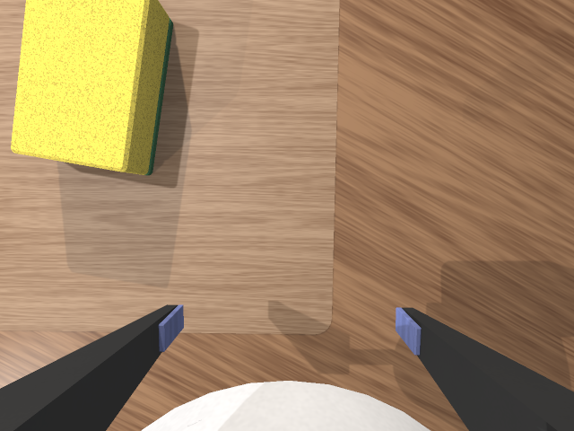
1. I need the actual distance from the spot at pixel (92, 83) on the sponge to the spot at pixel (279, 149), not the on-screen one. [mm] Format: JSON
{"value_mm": 123}
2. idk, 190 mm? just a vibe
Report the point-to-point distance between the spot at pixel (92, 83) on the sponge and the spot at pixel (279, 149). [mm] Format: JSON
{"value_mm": 123}
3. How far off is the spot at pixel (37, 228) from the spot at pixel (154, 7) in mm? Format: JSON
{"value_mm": 180}
